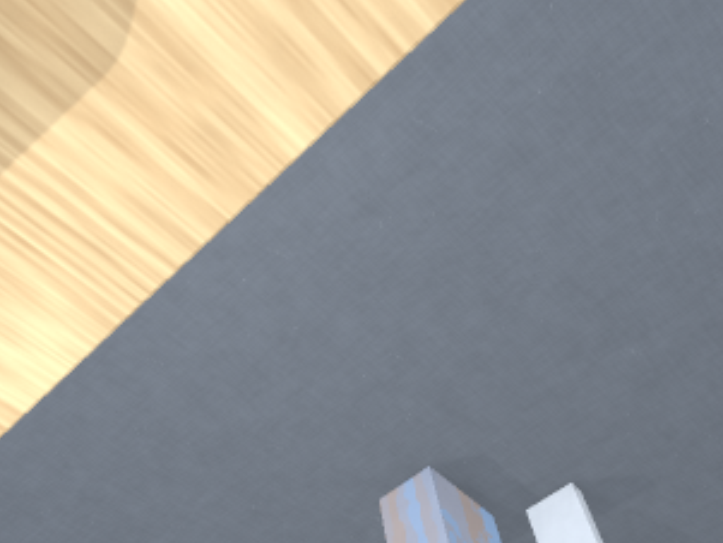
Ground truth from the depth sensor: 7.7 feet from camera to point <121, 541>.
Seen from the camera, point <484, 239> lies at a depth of 6.4 feet.
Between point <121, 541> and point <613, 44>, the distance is 5.9 feet.
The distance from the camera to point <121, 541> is 7.7 feet.
